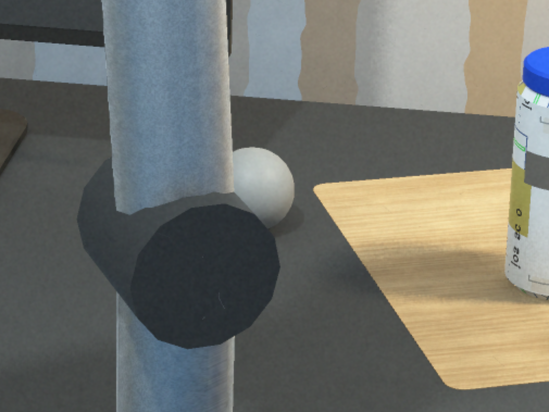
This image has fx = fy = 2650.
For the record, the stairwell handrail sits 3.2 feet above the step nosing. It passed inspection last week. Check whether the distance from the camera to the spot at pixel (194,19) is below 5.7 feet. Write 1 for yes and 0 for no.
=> 1
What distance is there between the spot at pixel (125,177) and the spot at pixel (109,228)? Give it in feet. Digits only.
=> 0.1
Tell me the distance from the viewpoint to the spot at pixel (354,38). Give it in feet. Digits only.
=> 7.2
